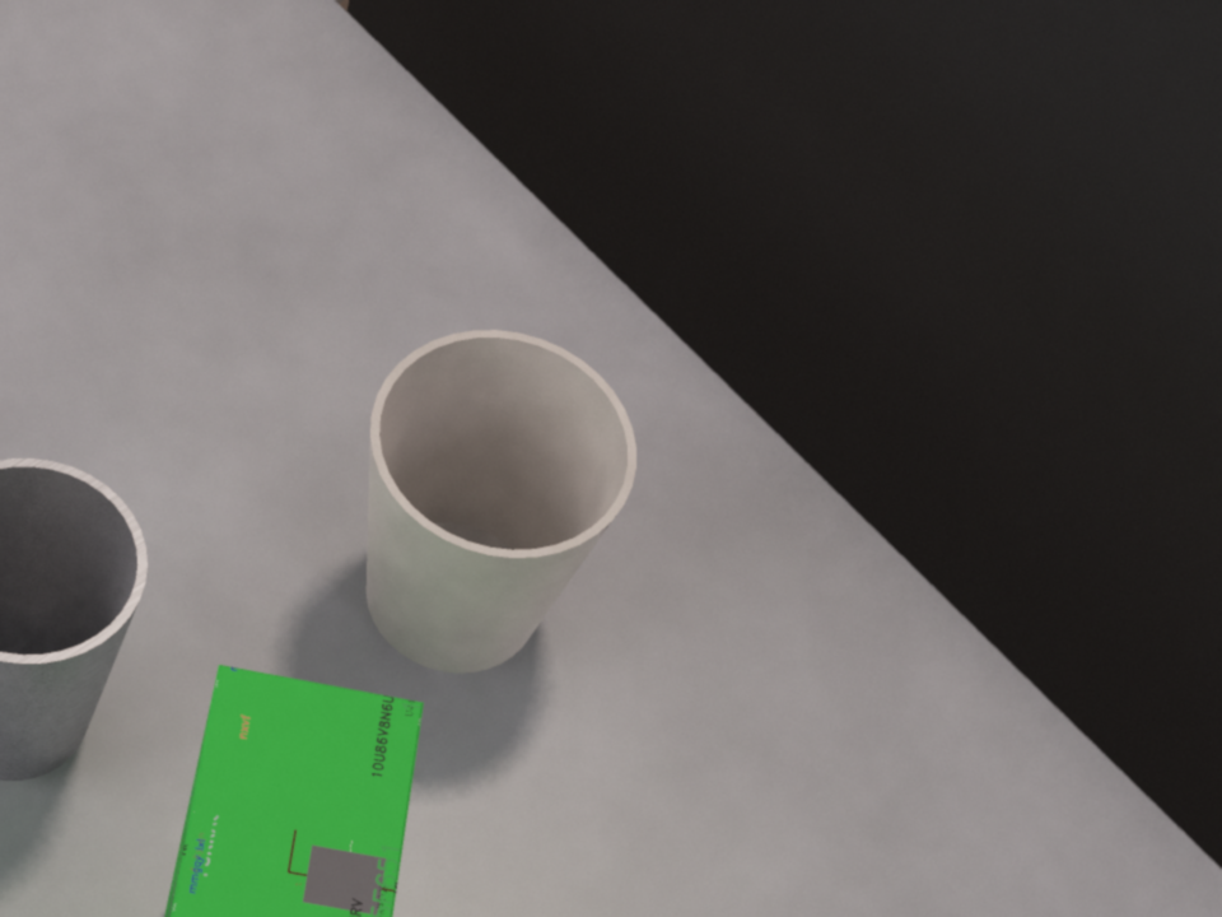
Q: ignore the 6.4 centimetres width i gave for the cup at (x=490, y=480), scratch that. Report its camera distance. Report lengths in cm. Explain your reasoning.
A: Actual span ≈ 8.3 cm
Opposite edges: (369, 498), (621, 505)
Span in the image = √((621 − 369)² + (505 − 498)²) = 252 px
Focal length ≈ 3060 px
Distance = focal length × actual span ÷ span in the image = 3060 × 8.3 ÷ 252 = 100.8 cm
